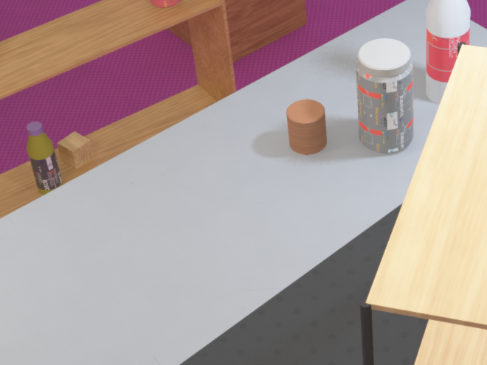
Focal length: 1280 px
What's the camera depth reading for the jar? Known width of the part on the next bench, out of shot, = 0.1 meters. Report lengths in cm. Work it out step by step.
Physical size ~ 7.3 cm
Edge pixels: (357, 96), (413, 95)
Size in pixels = sqrt((413 - 357)**2 + (96 - 95)**2) = 56 px
Depth = focal length * physical size / size in pixels = 1280 * 7.3 / 56 = 166.9 cm
